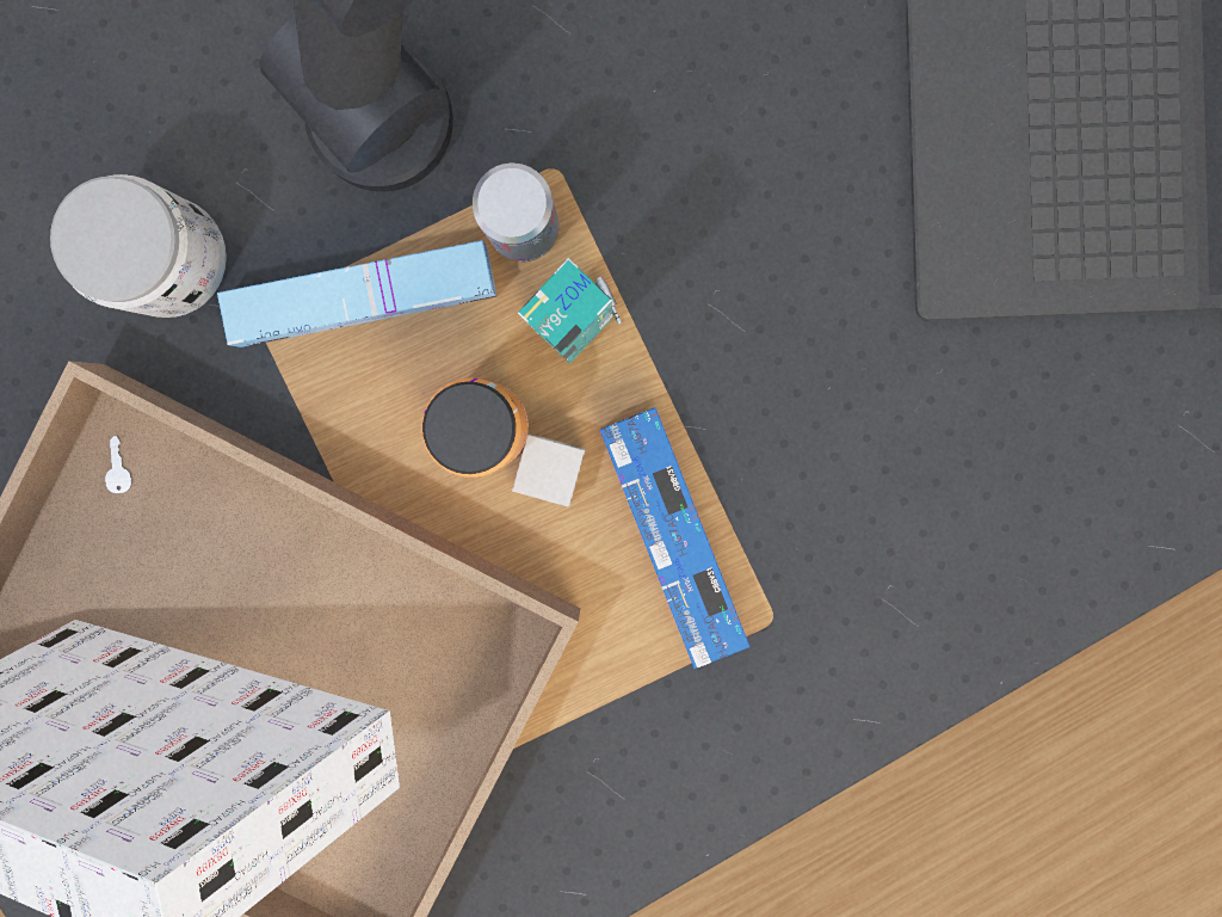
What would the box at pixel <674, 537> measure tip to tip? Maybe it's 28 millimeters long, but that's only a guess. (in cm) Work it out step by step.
Depth ≈ 112.2 cm
Edges: (627, 418), (721, 656)
Span in pixels = √((721 − 627)² + (656 − 418)²) = 256 px
Focal length ≈ 1550 px
True span = depth × span in pixels ÷ focal length = 112.2 × 256 ÷ 1550 = 18.5 cm
